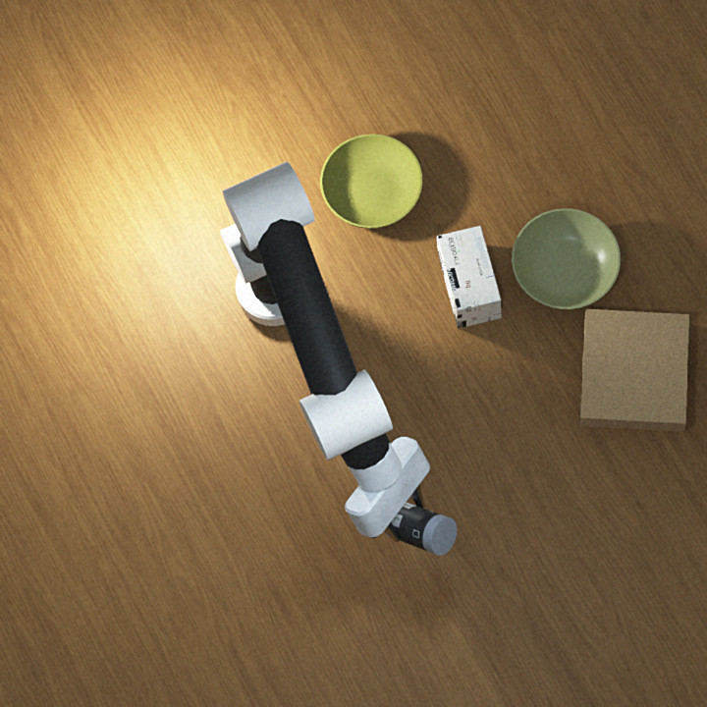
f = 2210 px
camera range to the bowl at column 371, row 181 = 3.4 m
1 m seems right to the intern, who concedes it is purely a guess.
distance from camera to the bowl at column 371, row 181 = 3.4 m
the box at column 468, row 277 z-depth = 3.3 m
